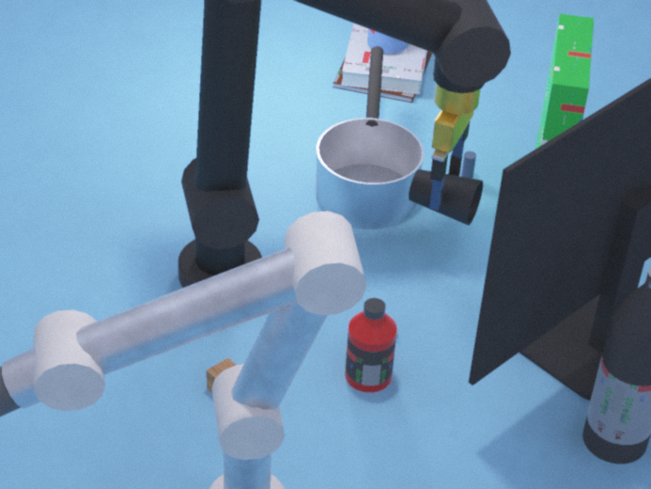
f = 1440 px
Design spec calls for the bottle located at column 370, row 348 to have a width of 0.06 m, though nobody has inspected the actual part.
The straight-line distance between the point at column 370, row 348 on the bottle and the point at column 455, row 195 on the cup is 0.31 m.
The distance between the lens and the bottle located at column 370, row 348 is 1.97 m.
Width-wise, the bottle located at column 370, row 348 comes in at 0.07 m.
